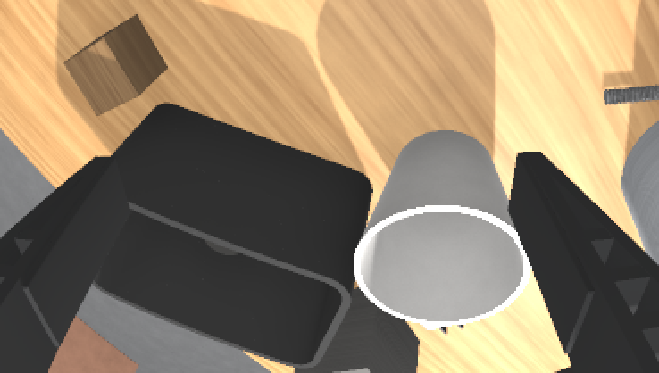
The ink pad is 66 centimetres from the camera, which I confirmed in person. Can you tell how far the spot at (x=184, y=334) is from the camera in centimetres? Its depth is about 195 cm.
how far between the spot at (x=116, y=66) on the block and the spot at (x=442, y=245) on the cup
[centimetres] That's roughly 19.3 cm.
